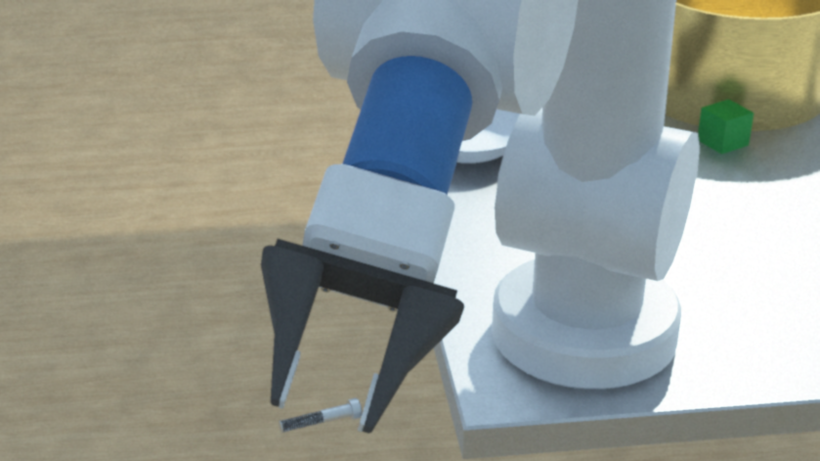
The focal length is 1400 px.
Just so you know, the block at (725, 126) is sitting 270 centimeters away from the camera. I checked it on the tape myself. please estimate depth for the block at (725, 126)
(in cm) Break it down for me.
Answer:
Depth ≈ 270.0 cm (from the question)
Answer: 270.0 cm
